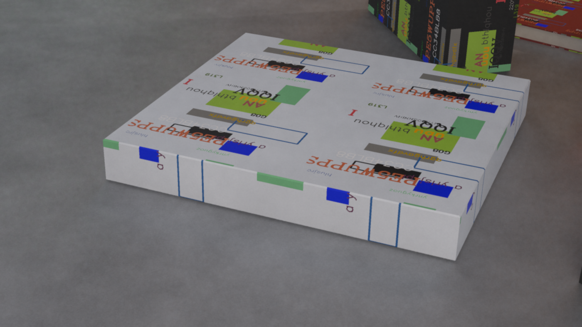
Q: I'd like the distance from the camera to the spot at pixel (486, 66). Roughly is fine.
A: Somewhere near 75 cm.
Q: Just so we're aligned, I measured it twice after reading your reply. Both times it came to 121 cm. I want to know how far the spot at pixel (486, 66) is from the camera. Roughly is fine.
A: That's 121 cm.
